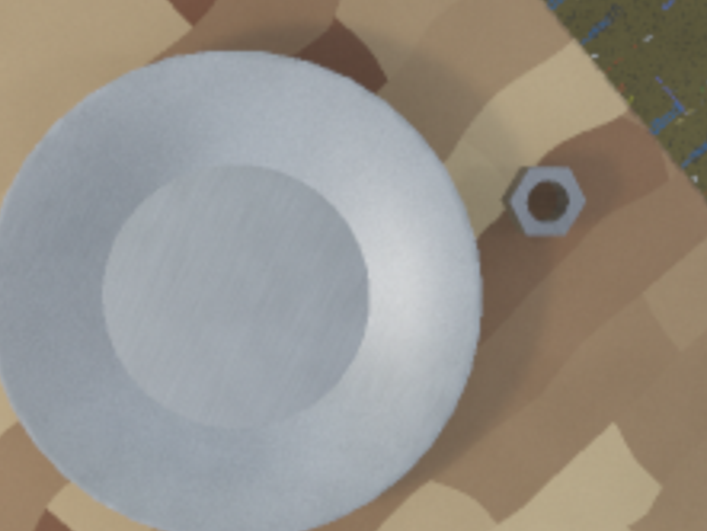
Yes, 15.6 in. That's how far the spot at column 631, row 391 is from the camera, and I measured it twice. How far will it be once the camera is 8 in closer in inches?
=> That would be 7.6 in.
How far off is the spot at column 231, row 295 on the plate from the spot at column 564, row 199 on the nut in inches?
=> 5.3 in
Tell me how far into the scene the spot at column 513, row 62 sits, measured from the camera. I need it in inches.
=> That's 14.8 in.
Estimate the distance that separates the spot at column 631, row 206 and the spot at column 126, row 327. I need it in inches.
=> 8.1 in
